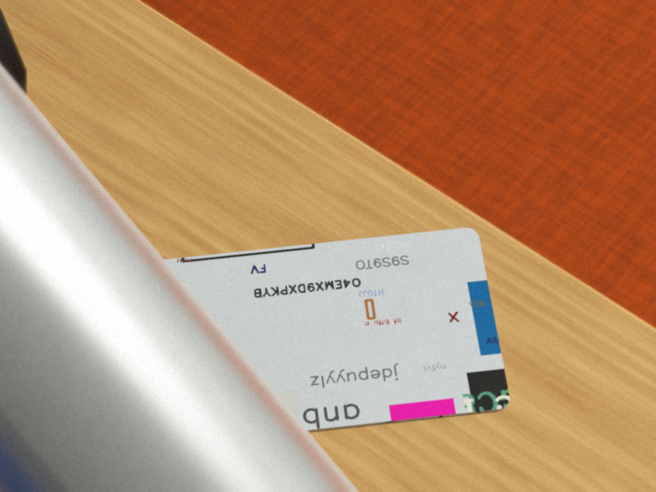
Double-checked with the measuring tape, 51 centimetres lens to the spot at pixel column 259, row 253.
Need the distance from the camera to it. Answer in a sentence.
Along the camera's viewing axis, the spot at pixel column 259, row 253 is 51 centimetres out.

